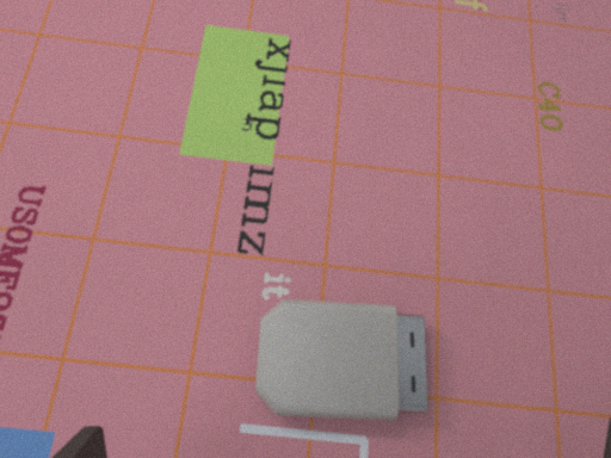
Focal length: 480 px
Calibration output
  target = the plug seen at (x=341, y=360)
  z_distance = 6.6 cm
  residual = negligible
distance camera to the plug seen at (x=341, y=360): 6.6 cm
